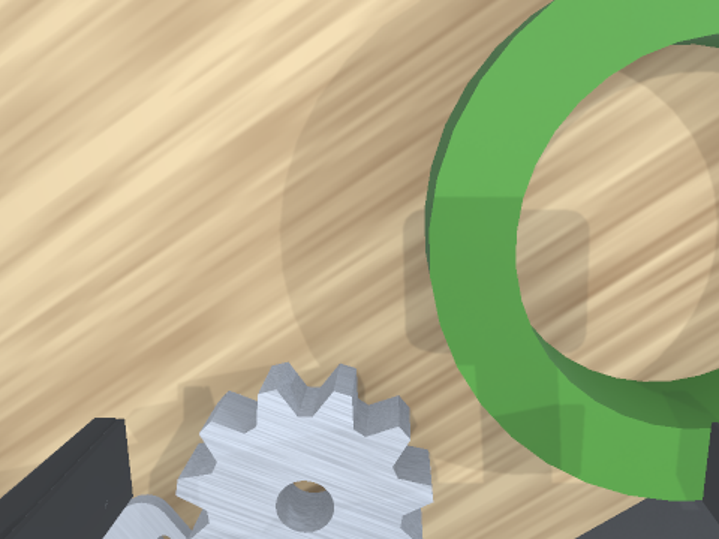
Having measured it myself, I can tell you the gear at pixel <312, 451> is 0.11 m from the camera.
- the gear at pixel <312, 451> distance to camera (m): 0.11
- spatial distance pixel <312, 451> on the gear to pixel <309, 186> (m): 0.043
